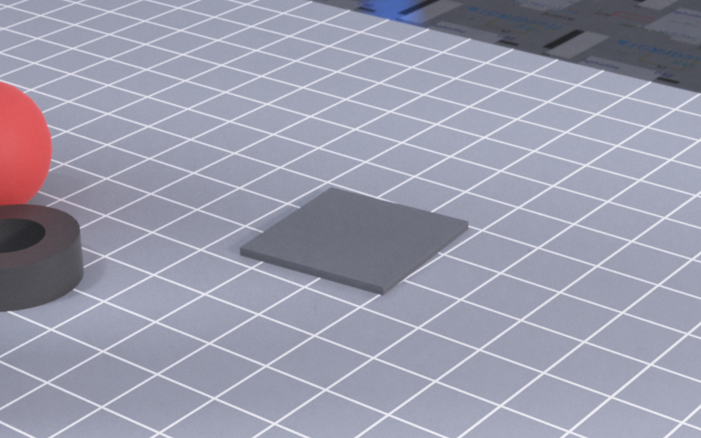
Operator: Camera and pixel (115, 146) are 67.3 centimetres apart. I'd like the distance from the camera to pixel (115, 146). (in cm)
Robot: 67.3
